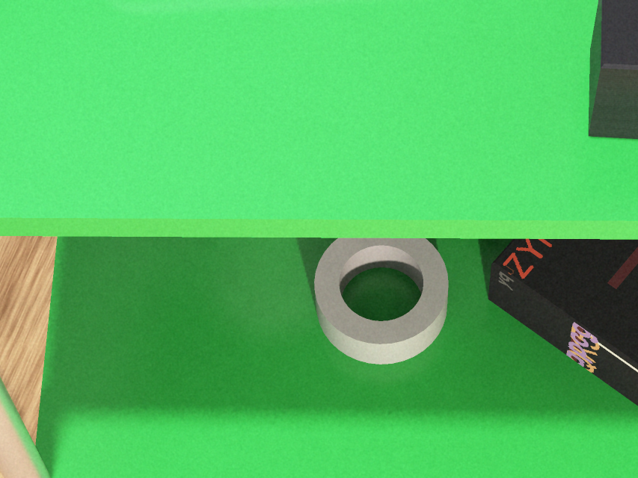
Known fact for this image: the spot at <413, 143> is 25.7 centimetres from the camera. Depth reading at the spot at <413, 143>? That's given as 25.7 centimetres.
